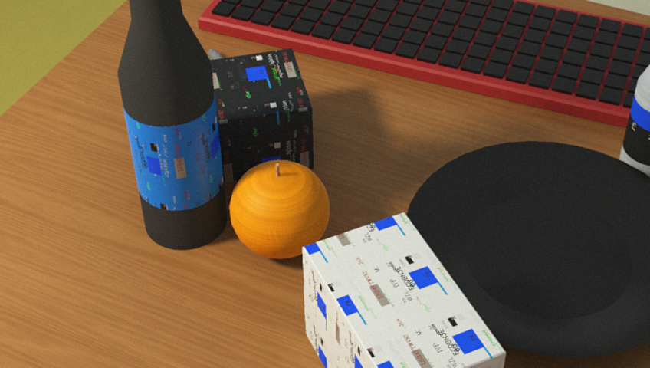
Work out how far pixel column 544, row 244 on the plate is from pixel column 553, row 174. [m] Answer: 0.067 metres.
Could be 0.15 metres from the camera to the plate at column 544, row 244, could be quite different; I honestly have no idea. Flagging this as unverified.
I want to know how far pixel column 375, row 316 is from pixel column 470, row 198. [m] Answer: 0.202 metres.
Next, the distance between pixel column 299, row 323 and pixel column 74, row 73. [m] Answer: 0.335 metres.
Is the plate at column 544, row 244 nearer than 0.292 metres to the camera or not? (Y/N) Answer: N.
